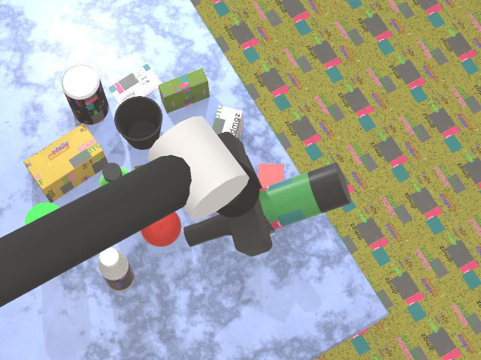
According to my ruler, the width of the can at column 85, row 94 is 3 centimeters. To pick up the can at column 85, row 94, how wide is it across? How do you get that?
Actual size = 3.0 cm (as stated)
No estimate is needed, so the answer is 3.0 cm.
